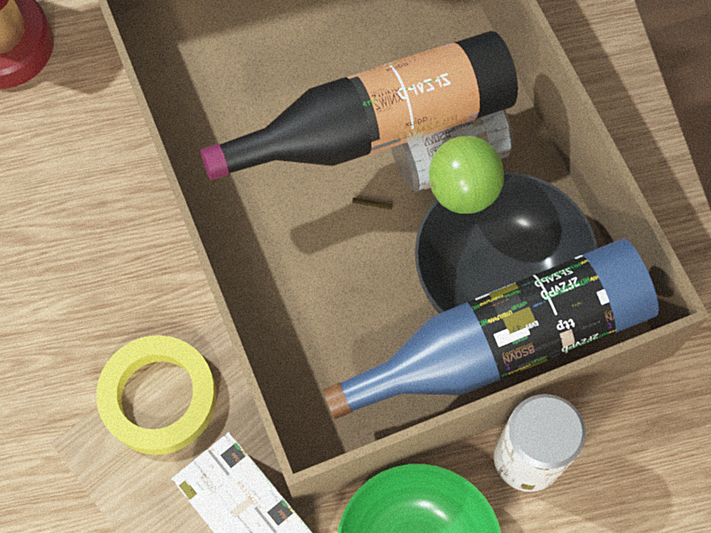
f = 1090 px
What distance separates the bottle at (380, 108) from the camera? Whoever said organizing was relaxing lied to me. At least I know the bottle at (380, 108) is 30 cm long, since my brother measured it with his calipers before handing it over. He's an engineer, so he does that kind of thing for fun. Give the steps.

Actual size ≈ 30.0 cm (as stated)
Opposite edges: (204, 165), (513, 64)
Size in pixels = sqrt((513 - 204)^2 + (165 - 64)^2) = 325 px
Distance from the camera = focal length * actual size / size in pixels = 1090 * 30.0 / 325 = 100.6 cm
